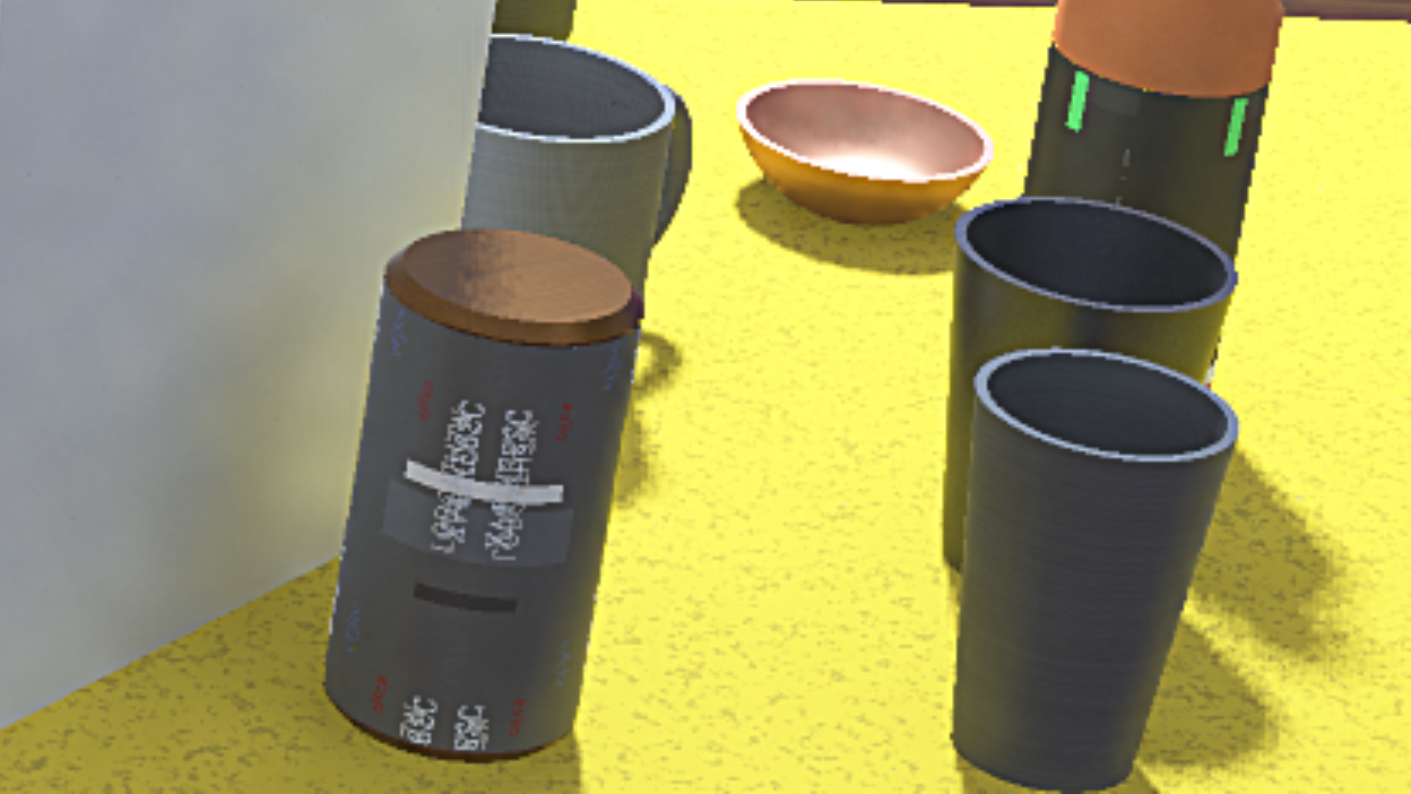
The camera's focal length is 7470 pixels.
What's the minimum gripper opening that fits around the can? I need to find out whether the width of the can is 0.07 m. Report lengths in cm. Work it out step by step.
Depth ≈ 187.4 cm
Opposite edges: (354, 474), (609, 517)
Size in the image = √((609 − 354)² + (517 − 474)²) = 259 px
Actual size = depth × size in the image ÷ focal length = 187.4 × 259 ÷ 7470 = 6.5 cm
